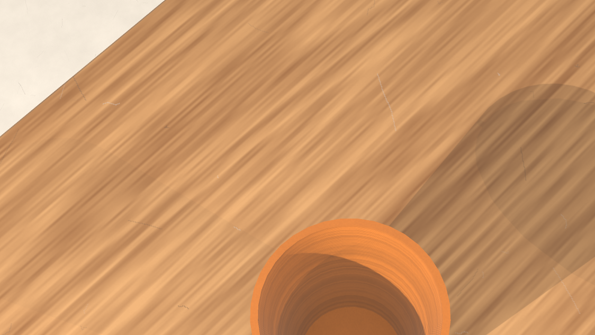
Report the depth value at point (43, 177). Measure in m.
0.494 m.

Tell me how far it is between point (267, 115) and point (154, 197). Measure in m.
0.071 m.

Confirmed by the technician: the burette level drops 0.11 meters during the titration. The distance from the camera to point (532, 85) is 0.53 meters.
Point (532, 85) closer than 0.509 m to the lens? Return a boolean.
False

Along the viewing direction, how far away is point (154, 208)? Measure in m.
0.515 m.

